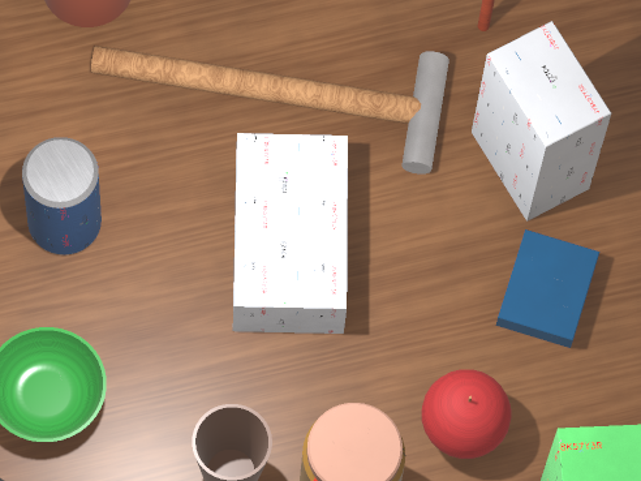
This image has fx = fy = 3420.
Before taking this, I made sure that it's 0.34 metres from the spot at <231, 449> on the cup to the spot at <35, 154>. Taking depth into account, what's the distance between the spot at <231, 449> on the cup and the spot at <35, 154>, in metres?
0.34 m
